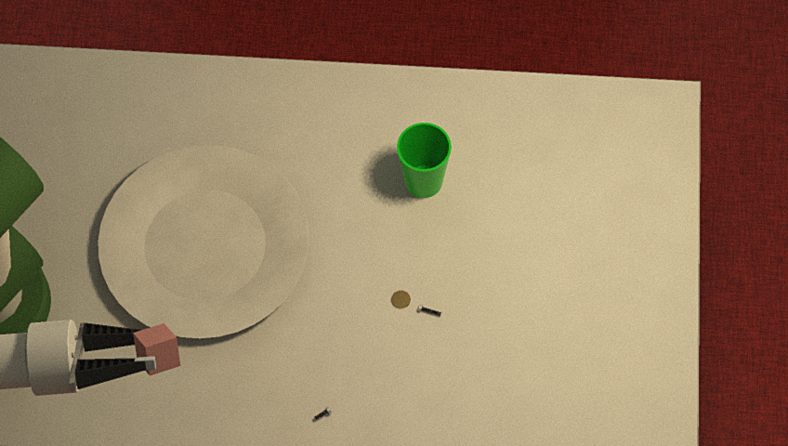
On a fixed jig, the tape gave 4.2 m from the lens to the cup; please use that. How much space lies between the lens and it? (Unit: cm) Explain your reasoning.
Distance = 420.0 cm (from the question)
So the depth is 420.0 cm.
